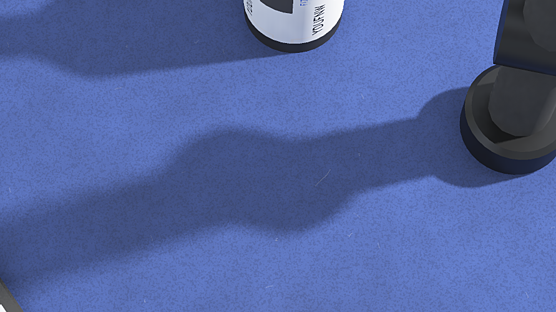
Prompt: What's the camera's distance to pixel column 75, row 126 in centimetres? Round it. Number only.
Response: 107

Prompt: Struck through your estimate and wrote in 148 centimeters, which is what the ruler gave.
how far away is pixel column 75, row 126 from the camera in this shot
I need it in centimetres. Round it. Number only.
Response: 148

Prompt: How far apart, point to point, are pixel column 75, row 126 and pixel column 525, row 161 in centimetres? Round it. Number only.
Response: 42

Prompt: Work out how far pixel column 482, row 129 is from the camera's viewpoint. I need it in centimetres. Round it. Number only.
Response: 143

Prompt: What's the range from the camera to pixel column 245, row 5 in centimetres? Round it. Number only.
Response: 150

